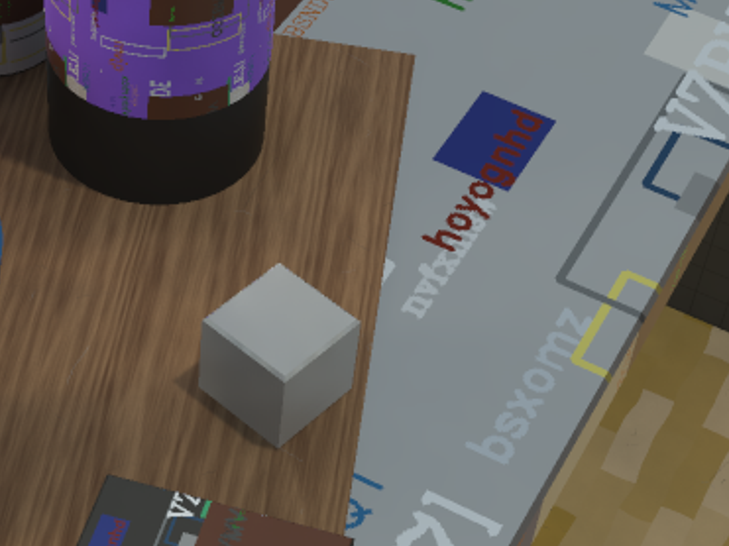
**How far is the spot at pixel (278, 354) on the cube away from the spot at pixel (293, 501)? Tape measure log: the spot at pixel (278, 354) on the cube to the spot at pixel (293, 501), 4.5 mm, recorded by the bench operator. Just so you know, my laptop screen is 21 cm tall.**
About 4.5 cm, going by the photo. Is 4.5 mm a typo?

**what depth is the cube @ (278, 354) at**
Depth: 58.5 cm.

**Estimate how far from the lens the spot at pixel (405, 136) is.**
It's roughly 70.7 cm from the lens.

